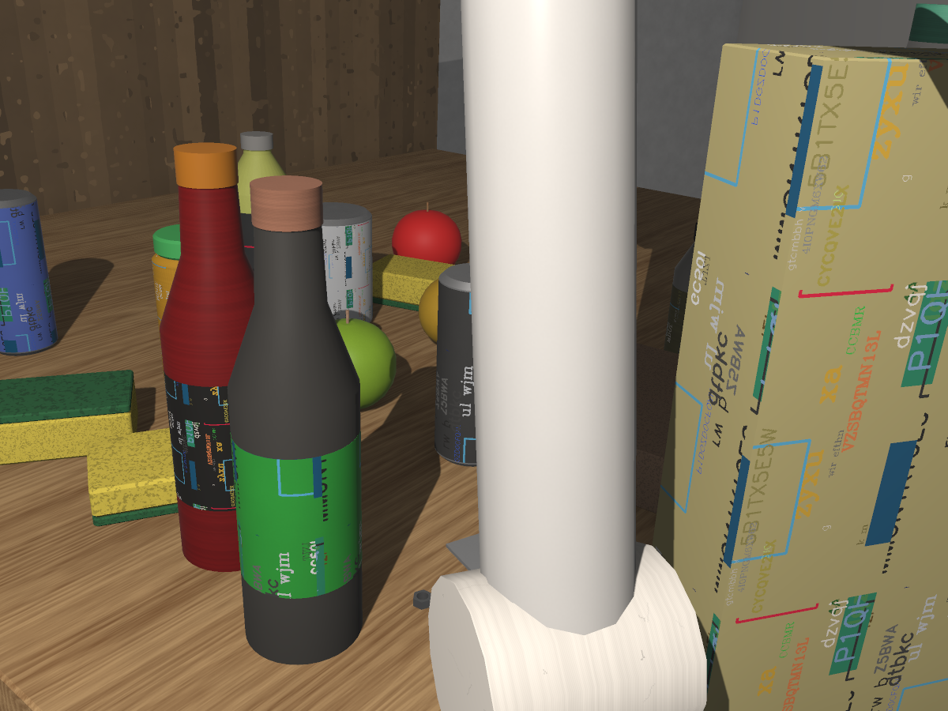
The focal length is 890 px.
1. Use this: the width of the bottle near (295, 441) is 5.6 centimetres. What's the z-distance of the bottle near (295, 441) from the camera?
Roughly 38.1 centimetres.
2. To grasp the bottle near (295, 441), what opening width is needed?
5.6 centimetres.
